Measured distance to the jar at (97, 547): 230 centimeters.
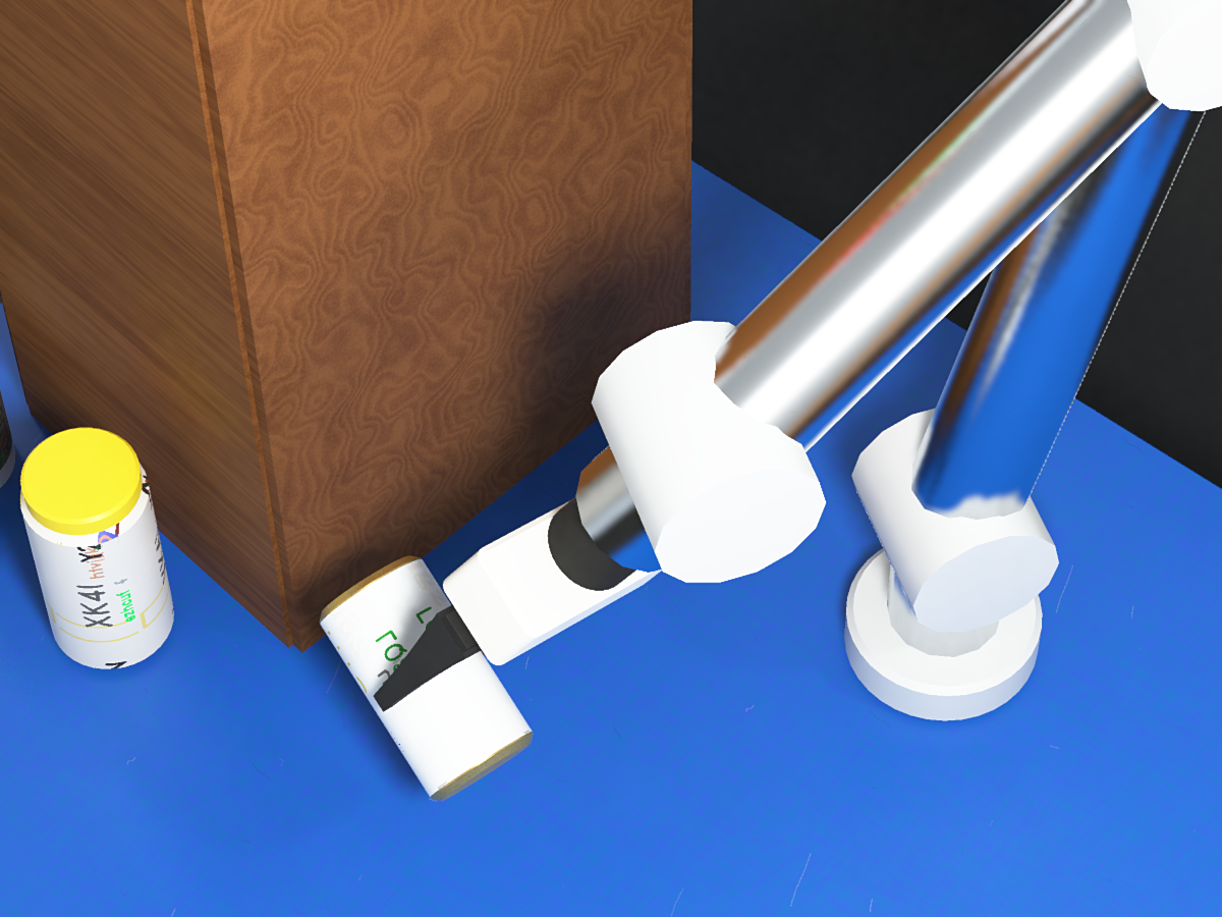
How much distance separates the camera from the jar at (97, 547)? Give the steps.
Depth ≈ 230.0 cm, as given
There's nothing to calculate: the depth is 230.0 cm.
